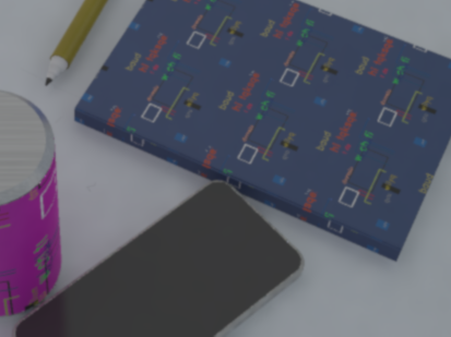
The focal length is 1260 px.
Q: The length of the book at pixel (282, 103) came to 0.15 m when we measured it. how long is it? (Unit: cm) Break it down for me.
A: Actual size = 15.0 cm (from the question)
No estimate is needed, so the answer is 15.0 cm.
